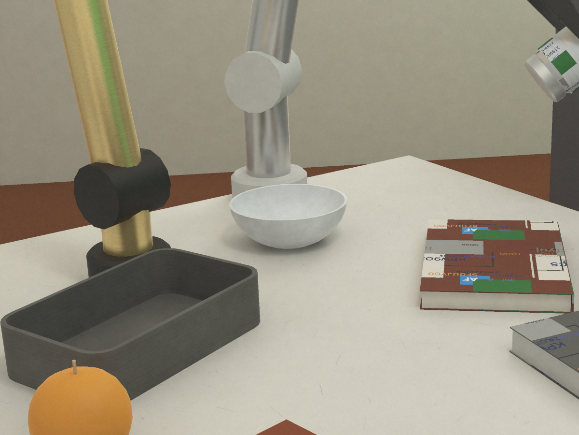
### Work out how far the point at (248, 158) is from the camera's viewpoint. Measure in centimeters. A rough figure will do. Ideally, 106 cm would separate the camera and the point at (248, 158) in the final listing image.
128 cm

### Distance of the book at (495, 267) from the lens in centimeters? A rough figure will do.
101 cm

